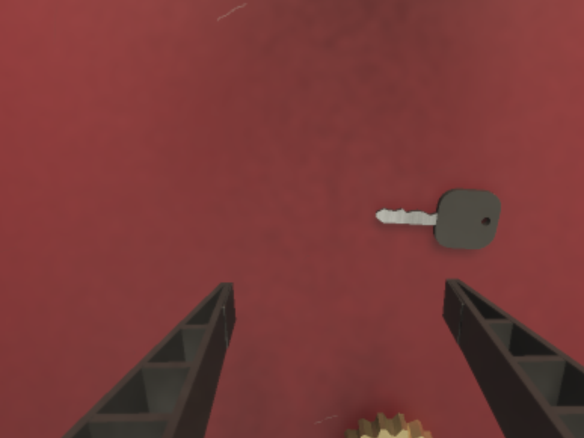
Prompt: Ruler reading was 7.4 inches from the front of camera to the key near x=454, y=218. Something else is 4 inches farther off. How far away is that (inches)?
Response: 11.4 inches

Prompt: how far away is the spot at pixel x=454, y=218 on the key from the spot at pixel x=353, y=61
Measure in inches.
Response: Roughly 3.2 inches

